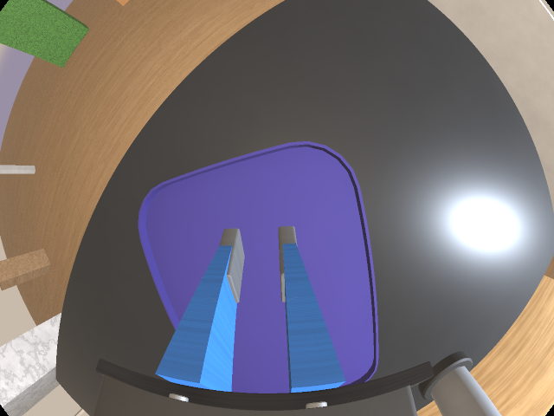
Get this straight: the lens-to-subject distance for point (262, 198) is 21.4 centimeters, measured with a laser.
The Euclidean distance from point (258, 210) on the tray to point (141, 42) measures 185.2 centimeters.
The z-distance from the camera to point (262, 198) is 21.4 centimeters.
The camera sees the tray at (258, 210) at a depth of 21.6 centimeters.
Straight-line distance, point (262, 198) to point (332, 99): 13 centimeters.
